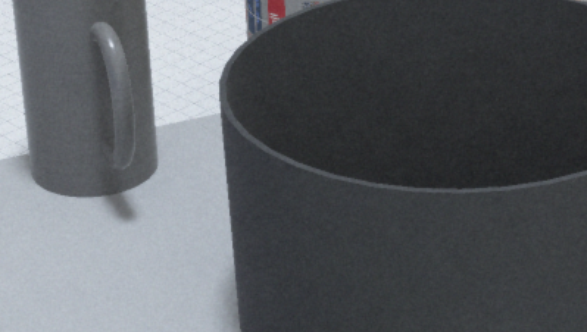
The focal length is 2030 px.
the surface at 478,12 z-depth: 95.3 cm.
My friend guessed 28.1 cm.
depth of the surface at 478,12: 95.3 cm.
